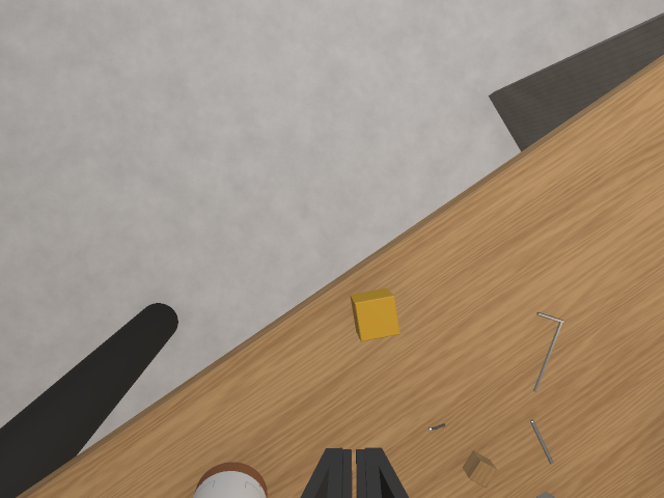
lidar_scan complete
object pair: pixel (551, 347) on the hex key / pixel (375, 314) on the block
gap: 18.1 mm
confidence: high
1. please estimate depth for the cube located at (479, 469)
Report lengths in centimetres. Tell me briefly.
Close to 46.1 centimetres.
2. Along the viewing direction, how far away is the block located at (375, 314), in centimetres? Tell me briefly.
Somewhere near 42 centimetres.
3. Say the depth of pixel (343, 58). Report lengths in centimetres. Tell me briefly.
Roughly 116.1 centimetres.
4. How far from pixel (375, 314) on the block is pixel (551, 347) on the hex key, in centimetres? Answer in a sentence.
About 18.1 centimetres, going by the photo. Is 18.1 mm a typo?
